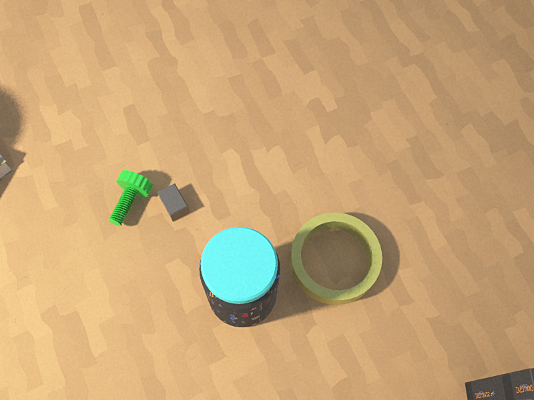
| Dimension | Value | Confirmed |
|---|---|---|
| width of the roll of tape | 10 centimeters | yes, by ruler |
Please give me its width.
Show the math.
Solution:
Actual span ≈ 10.0 cm (given)
Answer: 10.0 cm
